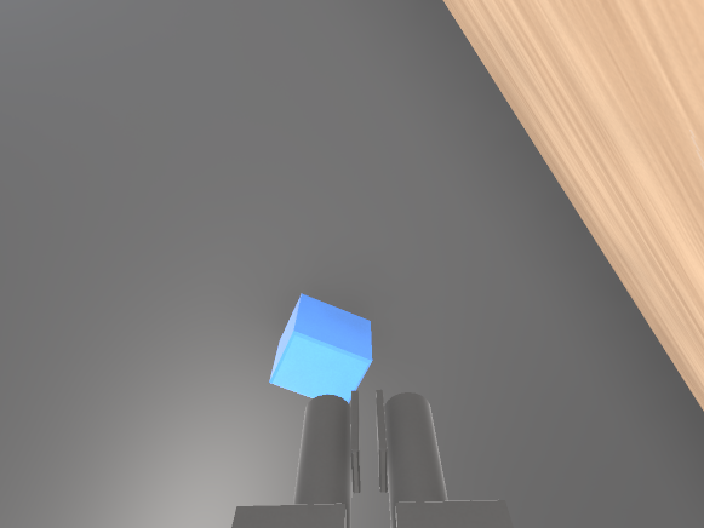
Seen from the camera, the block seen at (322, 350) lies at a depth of 8.6in.
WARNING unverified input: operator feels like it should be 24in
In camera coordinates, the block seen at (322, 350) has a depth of 8.6in.
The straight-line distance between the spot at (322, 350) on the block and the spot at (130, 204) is 4.1in.
